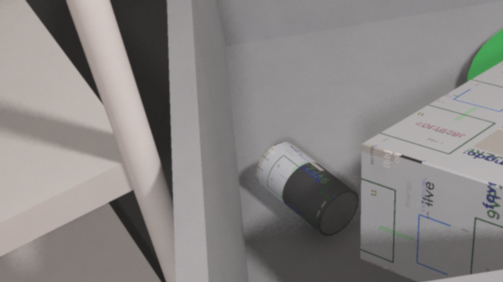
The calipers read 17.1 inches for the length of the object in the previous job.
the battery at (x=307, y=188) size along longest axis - 2.7 inches
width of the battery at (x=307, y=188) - 1.2 inches
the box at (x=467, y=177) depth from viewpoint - 16.5 inches
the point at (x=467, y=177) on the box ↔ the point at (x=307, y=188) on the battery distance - 6.4 inches
